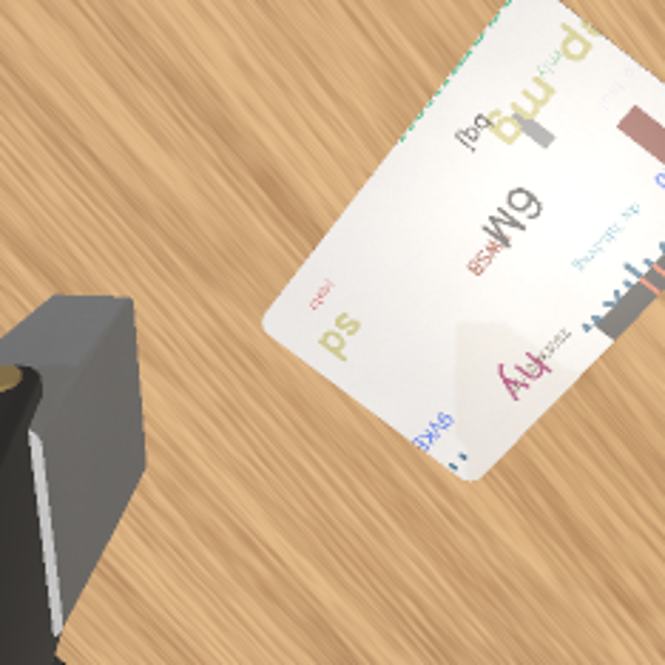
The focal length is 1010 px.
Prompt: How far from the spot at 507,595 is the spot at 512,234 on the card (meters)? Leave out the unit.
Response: 0.081

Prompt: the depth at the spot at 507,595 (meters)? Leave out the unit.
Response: 0.218

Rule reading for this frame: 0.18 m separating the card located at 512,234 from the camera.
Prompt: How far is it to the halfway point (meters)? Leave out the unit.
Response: 0.09

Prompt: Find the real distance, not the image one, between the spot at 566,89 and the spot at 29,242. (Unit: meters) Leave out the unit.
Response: 0.112

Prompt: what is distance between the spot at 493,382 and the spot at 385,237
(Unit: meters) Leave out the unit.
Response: 0.035

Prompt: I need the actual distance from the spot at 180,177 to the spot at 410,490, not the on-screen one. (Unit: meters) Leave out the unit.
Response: 0.078

